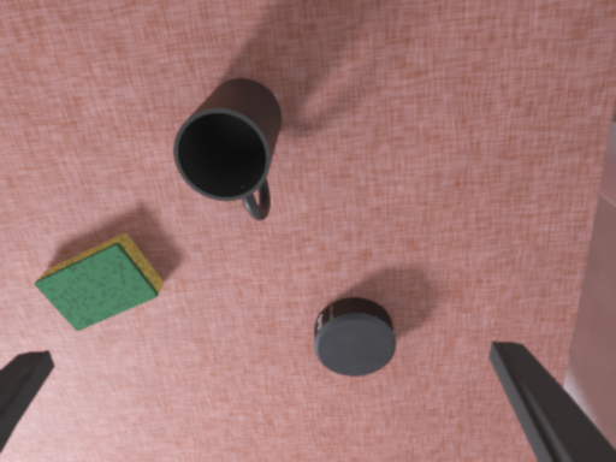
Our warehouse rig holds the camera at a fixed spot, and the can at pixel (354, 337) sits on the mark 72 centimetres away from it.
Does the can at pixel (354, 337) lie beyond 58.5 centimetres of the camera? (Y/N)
Y
